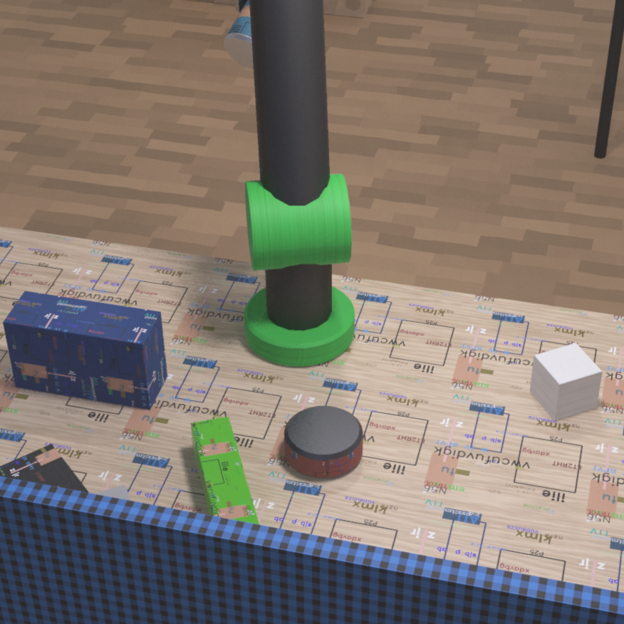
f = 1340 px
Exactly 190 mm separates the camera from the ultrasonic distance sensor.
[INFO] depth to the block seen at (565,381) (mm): 1471
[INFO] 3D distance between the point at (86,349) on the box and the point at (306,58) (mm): 400
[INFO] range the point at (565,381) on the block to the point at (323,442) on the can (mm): 276
